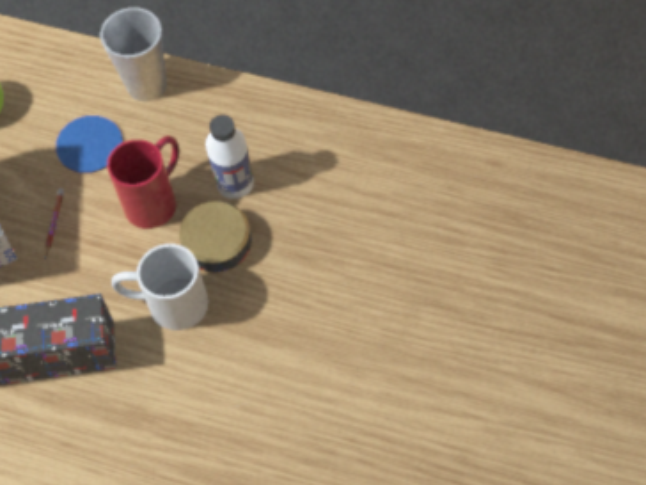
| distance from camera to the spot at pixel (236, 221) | 1.69 meters |
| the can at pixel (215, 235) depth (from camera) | 1.68 meters |
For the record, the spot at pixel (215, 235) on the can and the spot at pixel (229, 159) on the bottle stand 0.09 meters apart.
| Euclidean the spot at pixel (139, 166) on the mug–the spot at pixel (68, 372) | 0.26 meters |
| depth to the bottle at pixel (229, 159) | 1.58 meters |
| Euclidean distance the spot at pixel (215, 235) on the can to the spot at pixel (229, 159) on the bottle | 0.09 meters |
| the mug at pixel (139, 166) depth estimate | 1.64 meters |
